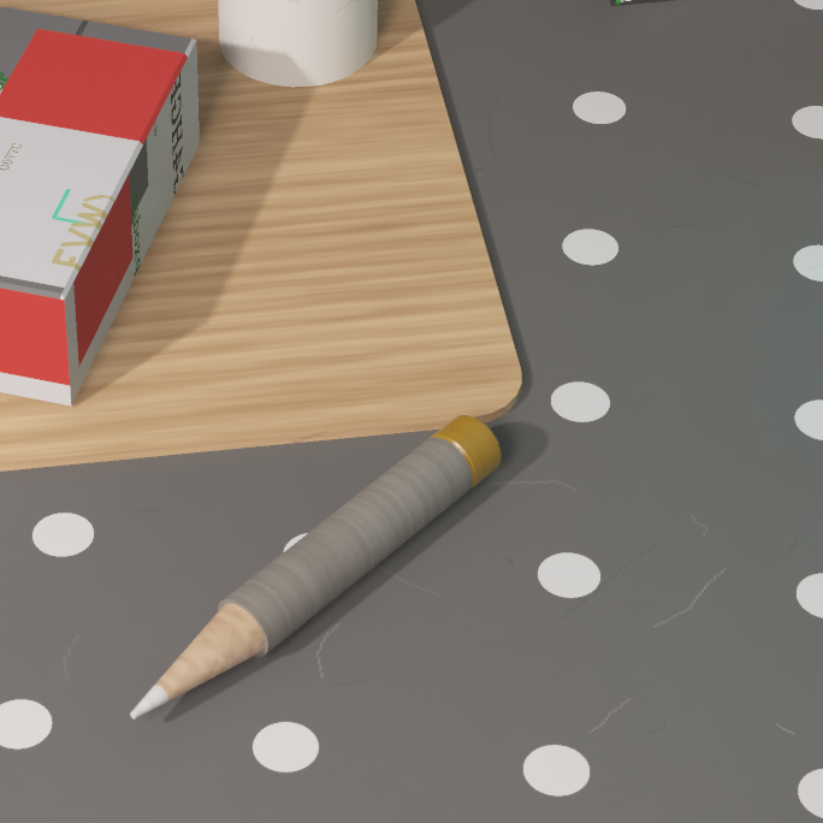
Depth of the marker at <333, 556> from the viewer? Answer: approx. 55.7 cm
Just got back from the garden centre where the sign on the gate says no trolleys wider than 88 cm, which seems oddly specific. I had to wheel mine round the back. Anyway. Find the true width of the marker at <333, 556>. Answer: approx. 1.2 cm
